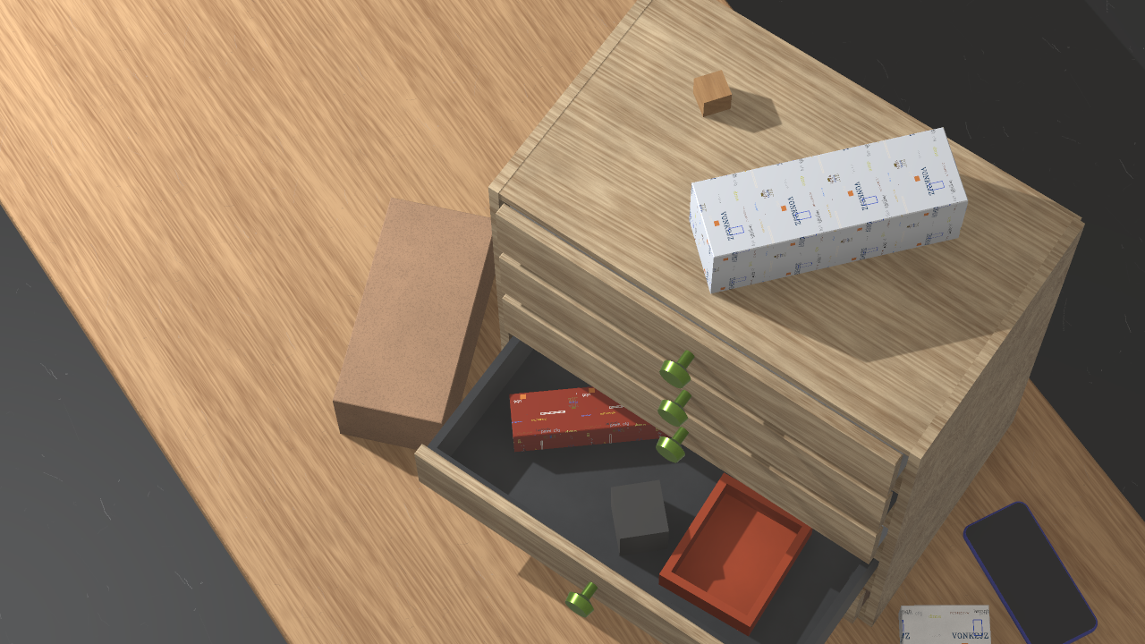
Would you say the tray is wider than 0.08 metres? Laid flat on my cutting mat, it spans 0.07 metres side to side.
Nope.
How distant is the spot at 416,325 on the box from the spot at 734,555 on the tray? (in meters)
0.28 metres.
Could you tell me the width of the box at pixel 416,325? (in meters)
0.08 metres.
